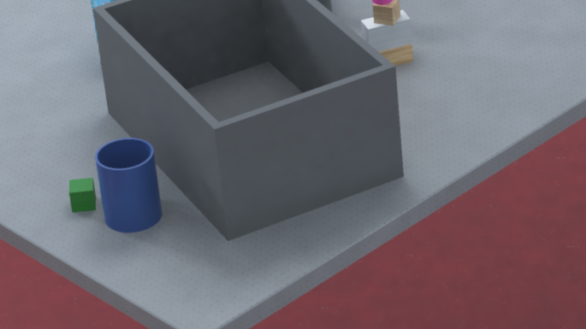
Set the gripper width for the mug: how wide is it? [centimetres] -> Roughly 7 centimeters.
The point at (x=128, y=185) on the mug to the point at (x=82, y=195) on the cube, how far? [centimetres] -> Around 10 centimeters.
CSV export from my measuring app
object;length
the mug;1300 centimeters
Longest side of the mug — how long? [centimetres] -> Roughly 12 centimeters. The 1300 centimeters figure must have the wrong number or unit.
